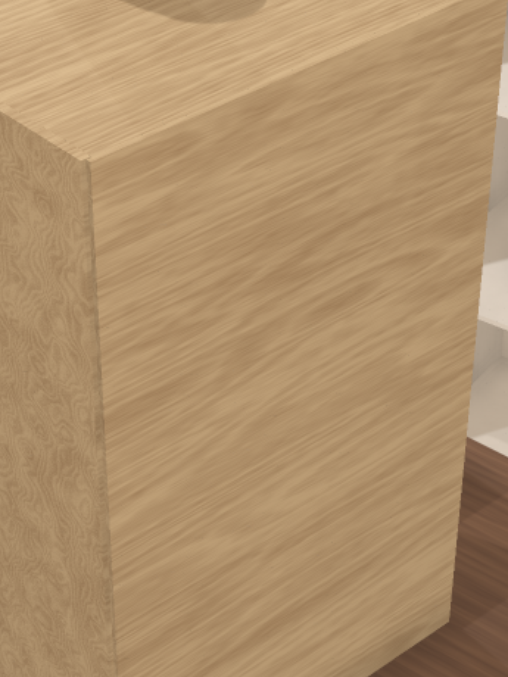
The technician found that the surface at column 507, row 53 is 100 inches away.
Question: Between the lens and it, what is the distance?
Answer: 100 inches

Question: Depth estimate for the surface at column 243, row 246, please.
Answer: approx. 42.7 inches

